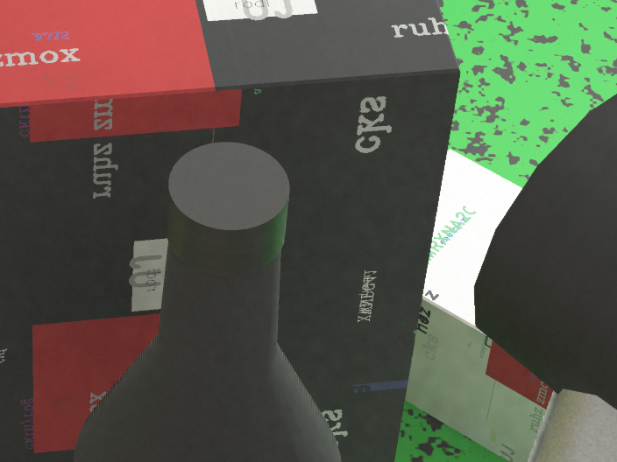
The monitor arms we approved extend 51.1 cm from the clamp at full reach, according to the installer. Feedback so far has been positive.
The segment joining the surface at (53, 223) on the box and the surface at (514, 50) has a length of 41.9 cm.
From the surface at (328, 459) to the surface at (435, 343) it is 23.9 cm.
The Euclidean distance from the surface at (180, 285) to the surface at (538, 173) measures 14.3 cm.
